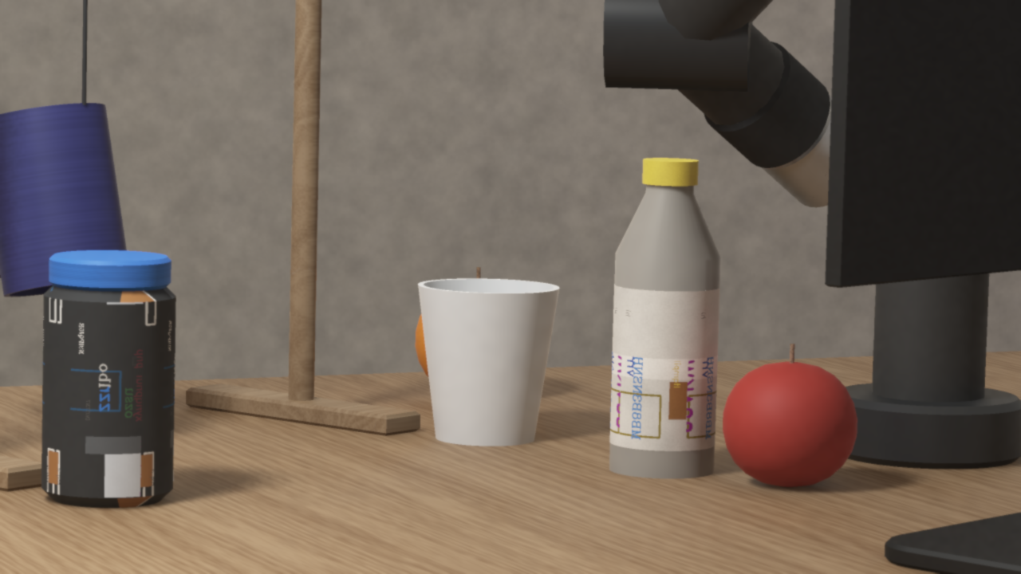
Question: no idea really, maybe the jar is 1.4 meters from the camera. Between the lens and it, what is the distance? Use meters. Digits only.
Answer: 1.7

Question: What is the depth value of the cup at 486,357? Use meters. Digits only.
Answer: 1.94

